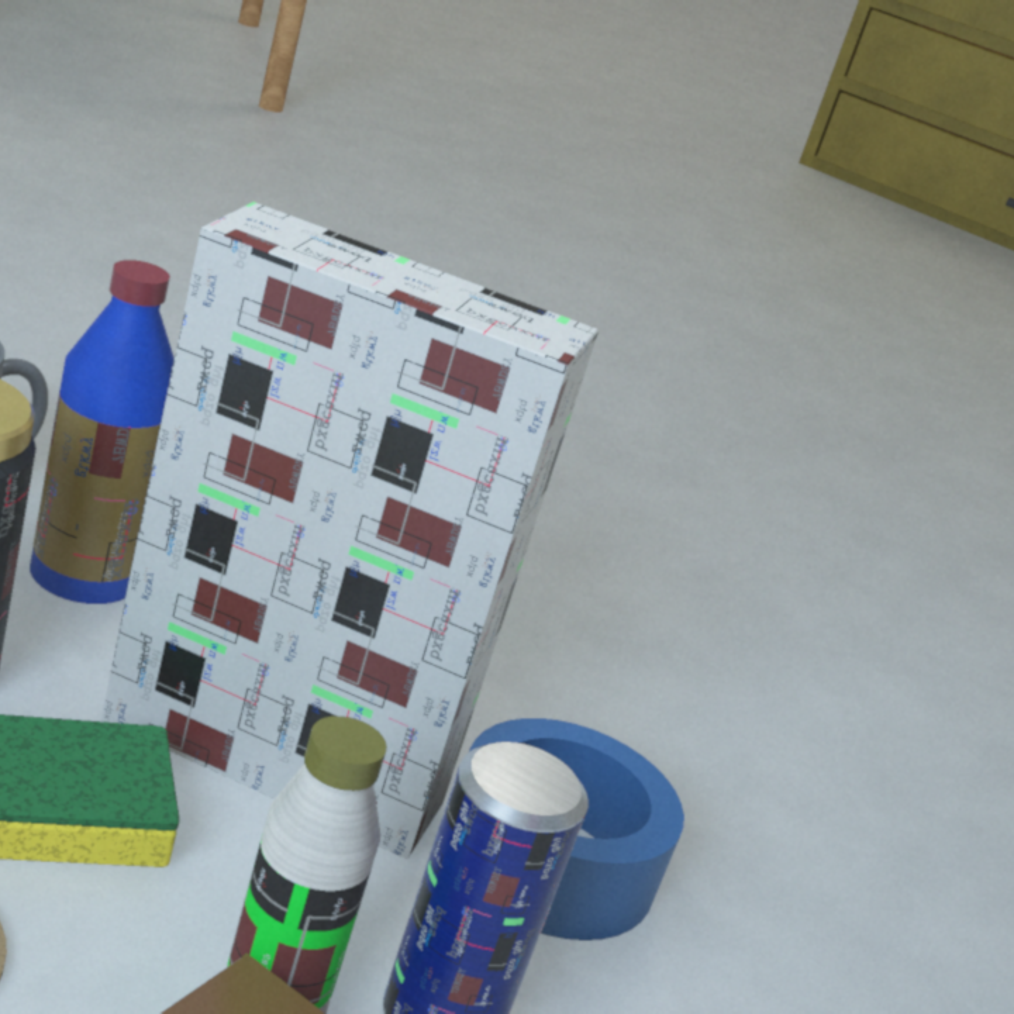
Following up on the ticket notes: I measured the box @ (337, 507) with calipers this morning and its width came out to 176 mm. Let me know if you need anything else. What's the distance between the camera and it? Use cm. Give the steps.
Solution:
Physical size = 17.6 cm (given)
Opposite edges: (152, 472), (512, 590)
Size in pixels = √((512 − 152)² + (590 − 472)²) = 379 px
Focal length ≈ 1690 px
Distance from the camera = focal length × physical size ÷ size in pixels = 1690 × 17.6 ÷ 379 = 78.5 cm
